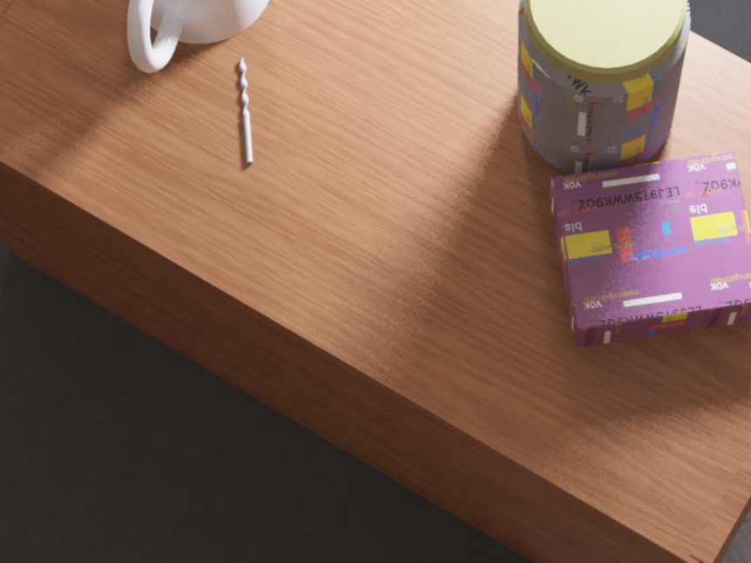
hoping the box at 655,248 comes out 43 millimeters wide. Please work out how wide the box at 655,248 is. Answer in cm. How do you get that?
Distance ≈ 99.0 cm
Endpoints: (561, 262), (750, 234)
Span in the image = √((750 − 561)² + (262 − 234)²) = 191 px
Focal length ≈ 2180 px
Actual span = distance × span in the image ÷ focal length = 99.0 × 191 ÷ 2180 = 8.7 cm
